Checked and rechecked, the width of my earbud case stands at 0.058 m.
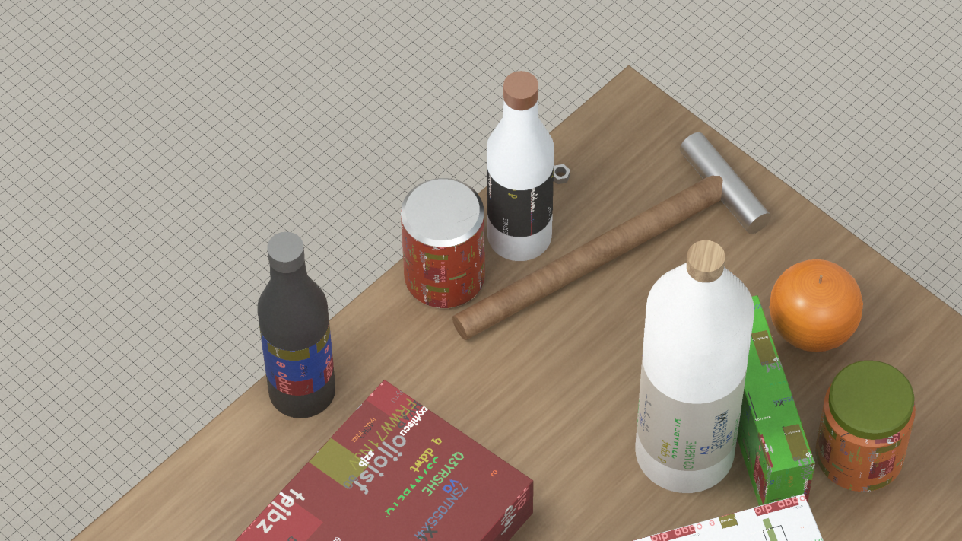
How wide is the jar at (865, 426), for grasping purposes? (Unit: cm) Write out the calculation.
Distance ≈ 238.9 cm
Endpoints: (821, 415), (910, 436)
Apparent span = √((910 − 821)² + (436 − 415)²) = 91 px
Focal length ≈ 2800 px
Real span = distance × apparent span ÷ focal length = 238.9 × 91 ÷ 2800 = 7.8 cm
